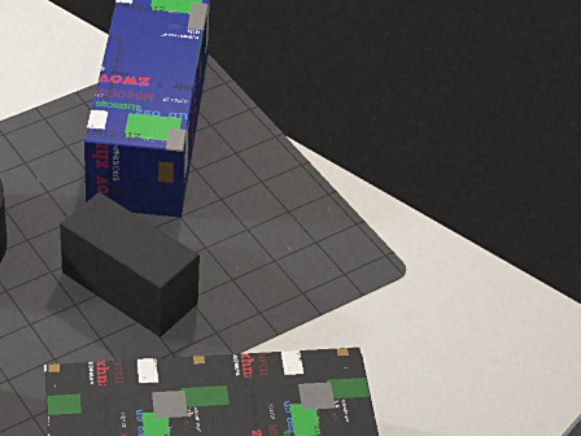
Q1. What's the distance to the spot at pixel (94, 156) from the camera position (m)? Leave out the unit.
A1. 1.23

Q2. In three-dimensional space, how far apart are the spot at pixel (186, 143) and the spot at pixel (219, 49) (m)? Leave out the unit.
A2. 1.28

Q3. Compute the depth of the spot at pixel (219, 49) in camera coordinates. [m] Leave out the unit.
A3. 2.51

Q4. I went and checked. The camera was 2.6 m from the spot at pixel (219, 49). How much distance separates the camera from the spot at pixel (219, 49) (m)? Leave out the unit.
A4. 2.6

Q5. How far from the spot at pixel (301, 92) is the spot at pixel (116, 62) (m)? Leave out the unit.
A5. 1.23

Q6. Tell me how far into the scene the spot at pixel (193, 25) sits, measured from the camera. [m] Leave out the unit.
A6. 1.36

